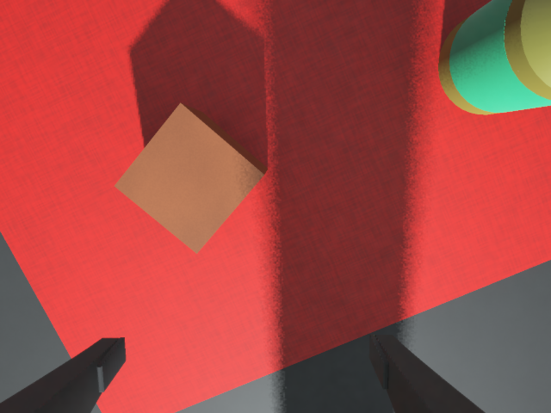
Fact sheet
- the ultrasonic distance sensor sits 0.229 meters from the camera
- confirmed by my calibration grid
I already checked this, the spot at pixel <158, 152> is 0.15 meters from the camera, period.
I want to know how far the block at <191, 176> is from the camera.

The camera is 0.151 meters from the block at <191, 176>.

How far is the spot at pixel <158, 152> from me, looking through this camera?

It's 0.15 meters, as stated.

